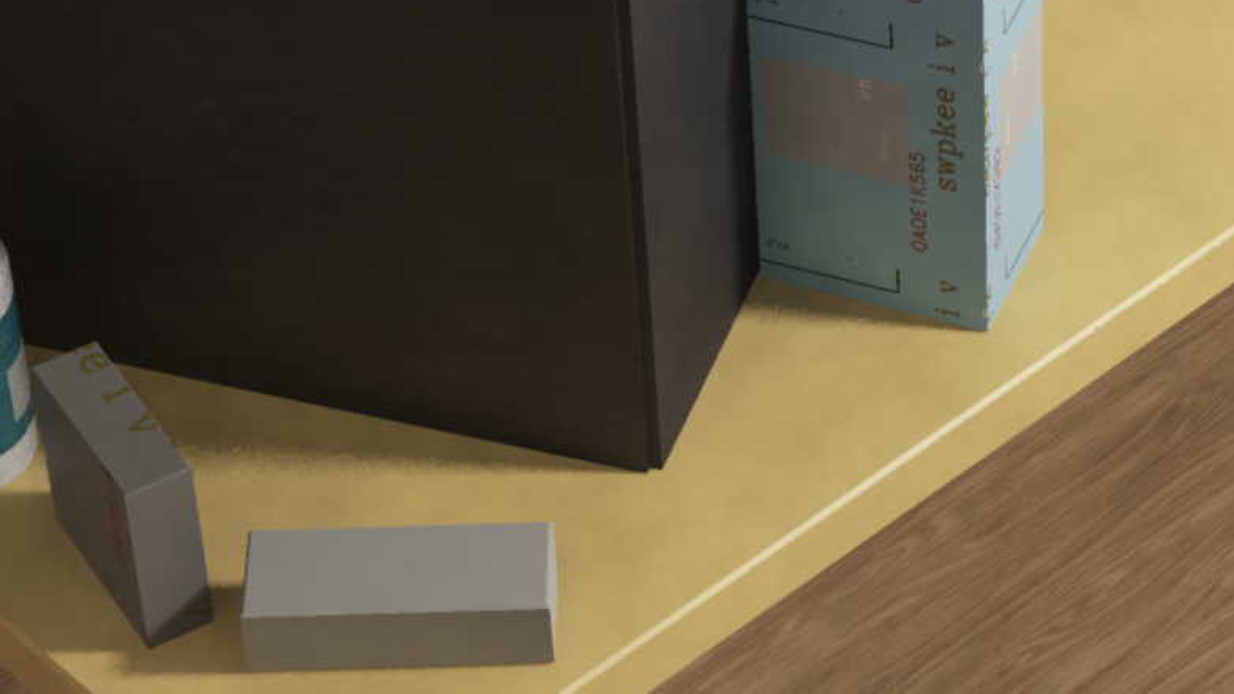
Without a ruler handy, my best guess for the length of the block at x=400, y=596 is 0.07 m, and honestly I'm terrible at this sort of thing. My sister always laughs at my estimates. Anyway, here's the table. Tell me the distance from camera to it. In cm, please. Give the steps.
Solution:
Actual size ~ 11.4 cm
Opposite edges: (241, 600), (555, 592)
Size in the image = sqrt((555 - 241)**2 + (600 - 592)**2) = 314 px
Focal length ~ 5160 px
Distance from the camera = focal length * actual size / size in the image = 5160 * 11.4 / 314 = 187.3 cm
